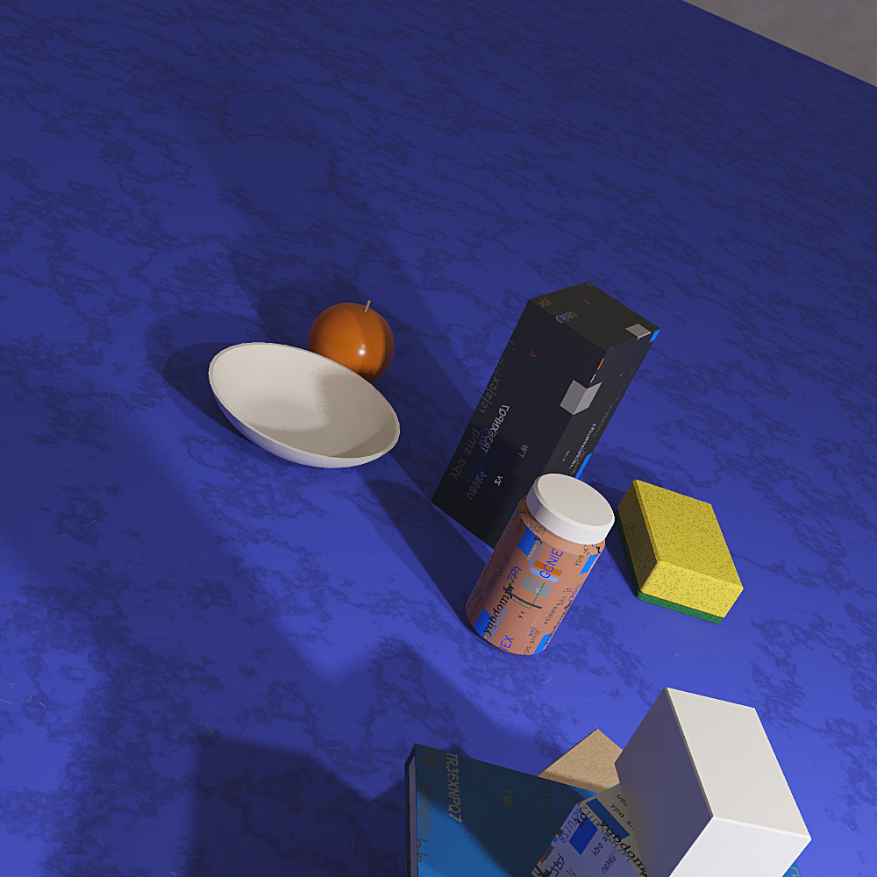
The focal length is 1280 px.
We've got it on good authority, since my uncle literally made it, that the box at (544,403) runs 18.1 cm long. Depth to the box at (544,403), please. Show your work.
Real span ~ 18.1 cm, as given
Edge pixels: (473, 534), (605, 293)
Apparent span = sqrt((605 - 473)**2 + (534 - 293)**2) = 275 px
Distance = focal length * real span / apparent span = 1280 * 18.1 / 275 = 84.2 cm
